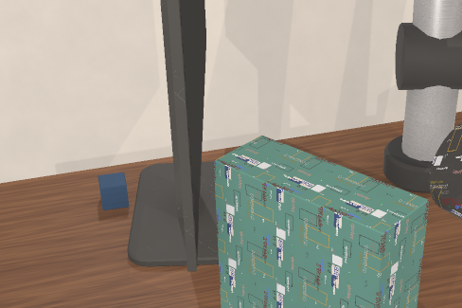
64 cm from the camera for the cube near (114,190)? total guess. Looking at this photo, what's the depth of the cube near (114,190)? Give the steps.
Physical span ≈ 3.2 cm
Edge pixels: (100, 193), (126, 189)
Apparent span = √((126 - 100)² + (193 - 189)²) = 26 px
Focal length ≈ 810 px
Distance = focal length × physical span / apparent span = 810 × 3.2 / 26 = 99.7 cm
